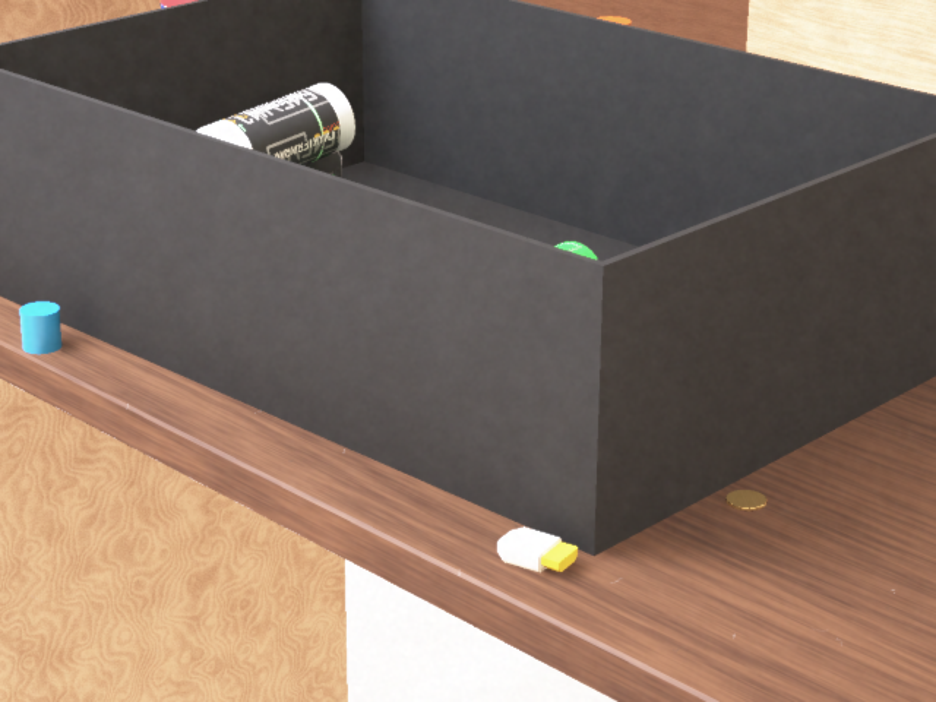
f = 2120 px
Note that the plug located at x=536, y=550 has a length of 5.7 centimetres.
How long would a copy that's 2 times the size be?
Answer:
11.4 centimetres
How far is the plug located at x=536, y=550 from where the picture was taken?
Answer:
156.4 centimetres
